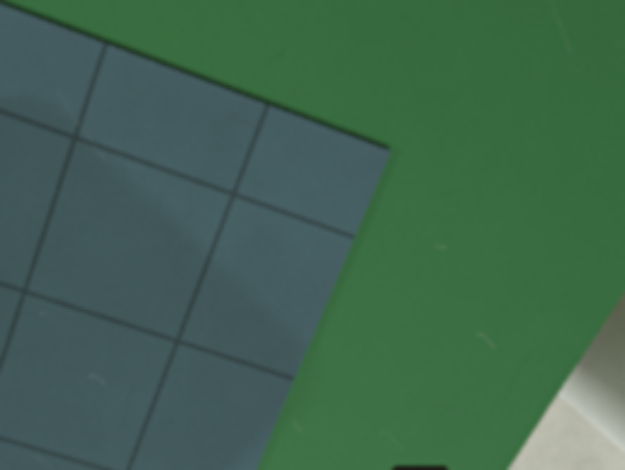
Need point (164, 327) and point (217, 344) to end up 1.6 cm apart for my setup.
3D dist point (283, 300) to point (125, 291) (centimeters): 5.9
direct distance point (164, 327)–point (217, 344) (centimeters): 2.1
